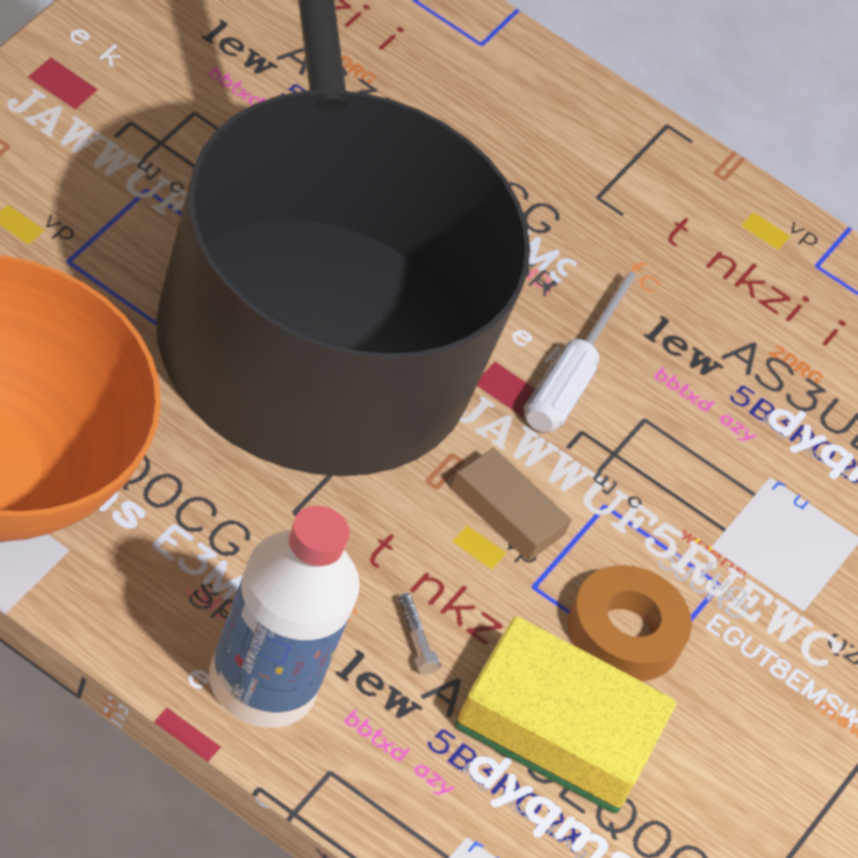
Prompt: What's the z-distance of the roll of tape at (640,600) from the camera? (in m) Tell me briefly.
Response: The camera is separated from the roll of tape at (640,600) by 2.08 m.

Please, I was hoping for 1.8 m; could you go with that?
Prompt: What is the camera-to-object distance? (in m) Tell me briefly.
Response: The camera is separated from the roll of tape at (640,600) by 2.08 m.

